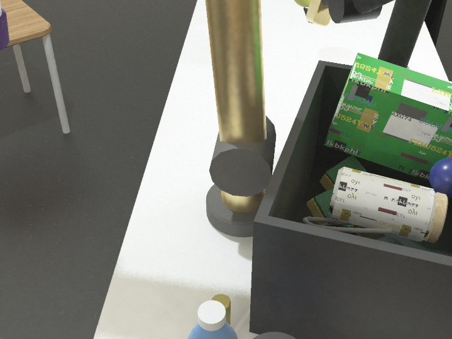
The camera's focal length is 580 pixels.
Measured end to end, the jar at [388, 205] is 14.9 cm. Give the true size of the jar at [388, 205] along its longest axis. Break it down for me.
True size = 14.9 cm (as stated)
Answer: 14.9 cm
